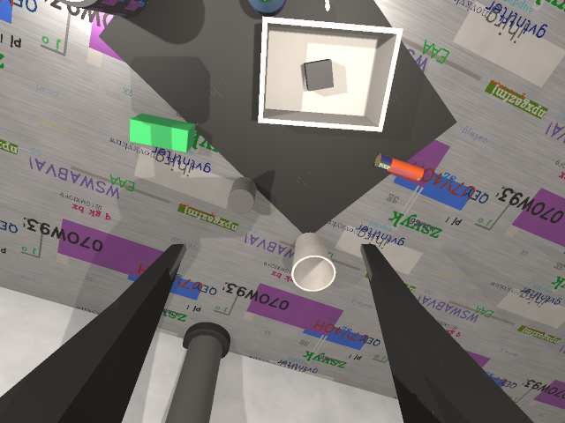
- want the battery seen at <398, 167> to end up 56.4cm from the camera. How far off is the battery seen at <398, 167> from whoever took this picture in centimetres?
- 49.1cm
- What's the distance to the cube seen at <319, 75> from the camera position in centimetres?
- 42.2cm
